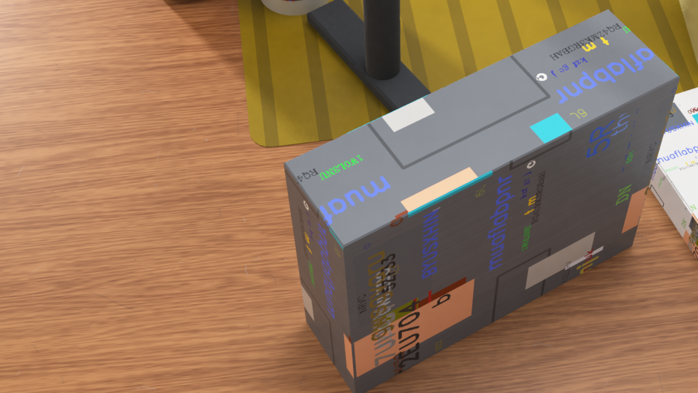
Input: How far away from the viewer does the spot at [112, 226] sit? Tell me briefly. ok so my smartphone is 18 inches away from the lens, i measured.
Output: 29.4 inches.
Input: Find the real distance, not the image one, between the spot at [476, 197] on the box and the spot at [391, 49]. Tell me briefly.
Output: Somewhere around 9.1 inches.
